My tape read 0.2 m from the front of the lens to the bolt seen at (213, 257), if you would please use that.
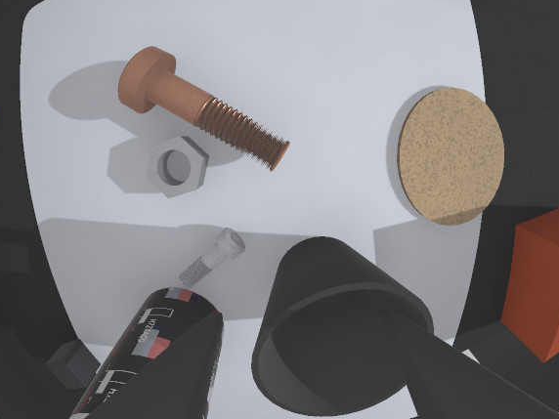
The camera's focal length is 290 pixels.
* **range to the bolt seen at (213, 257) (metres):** 0.2
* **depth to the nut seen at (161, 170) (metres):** 0.188
